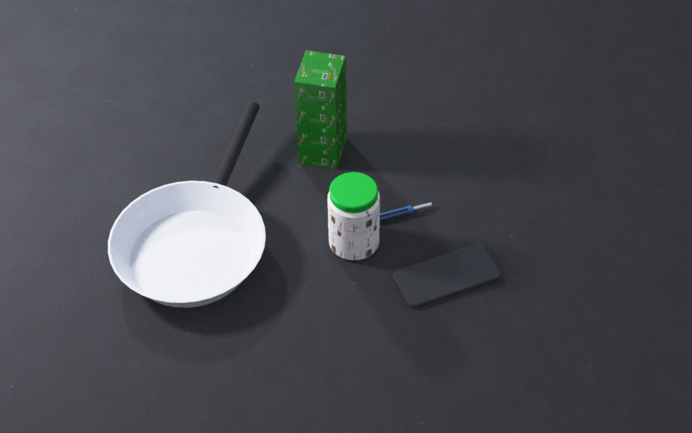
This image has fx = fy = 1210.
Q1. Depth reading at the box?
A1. Approx. 1.91 metres

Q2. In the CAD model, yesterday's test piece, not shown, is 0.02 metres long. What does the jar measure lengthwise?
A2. Approx. 0.14 metres

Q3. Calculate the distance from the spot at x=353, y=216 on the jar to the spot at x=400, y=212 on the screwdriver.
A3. Approx. 0.15 metres

